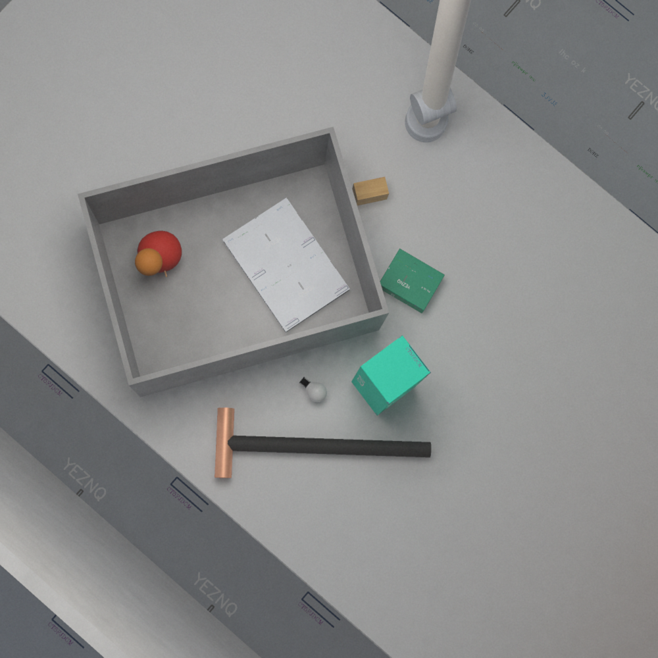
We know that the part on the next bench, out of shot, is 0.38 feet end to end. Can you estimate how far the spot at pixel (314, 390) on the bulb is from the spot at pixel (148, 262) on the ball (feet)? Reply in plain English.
About 1.1 feet, straight-line.
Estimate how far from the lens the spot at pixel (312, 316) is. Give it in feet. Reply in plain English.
Its depth is about 6.6 feet.
